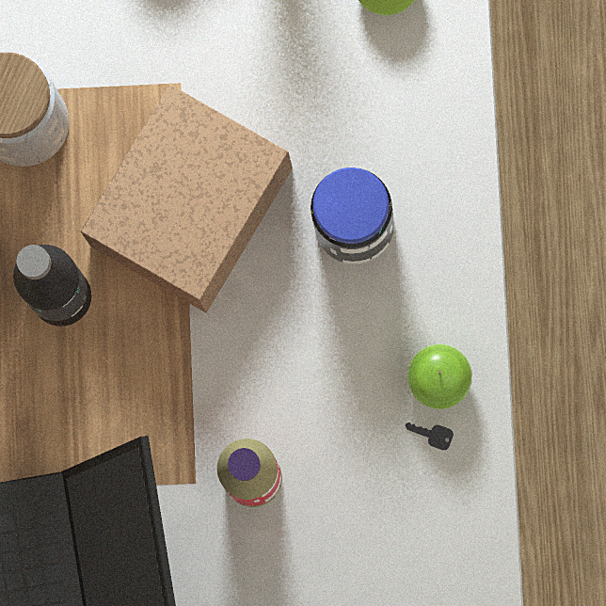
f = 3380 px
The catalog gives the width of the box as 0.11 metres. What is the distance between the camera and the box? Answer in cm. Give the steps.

Actual size = 11.0 cm (as stated)
Edge pixels: (124, 160), (251, 236)
Size in the image = √((251 − 124)² + (236 − 160)²) = 148 px
Depth = focal length × actual size / size in the image = 3380 × 11.0 / 148 = 251.2 cm
